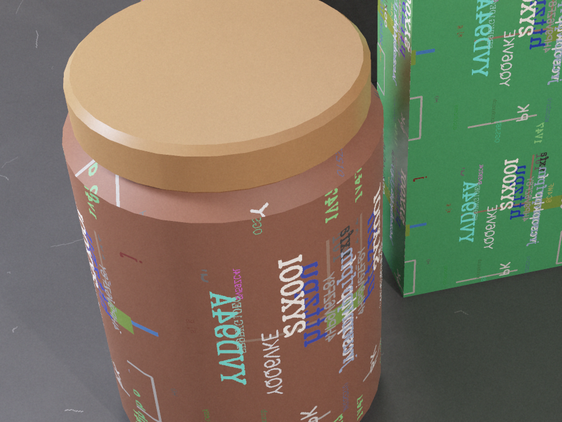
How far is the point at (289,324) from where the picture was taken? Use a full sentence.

In camera coordinates, the point at (289,324) has a depth of 29.3cm.

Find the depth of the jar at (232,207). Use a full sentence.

The jar at (232,207) has a depth from the camera of 26.5cm.

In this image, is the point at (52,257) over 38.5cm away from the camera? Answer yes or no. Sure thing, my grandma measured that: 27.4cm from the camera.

no

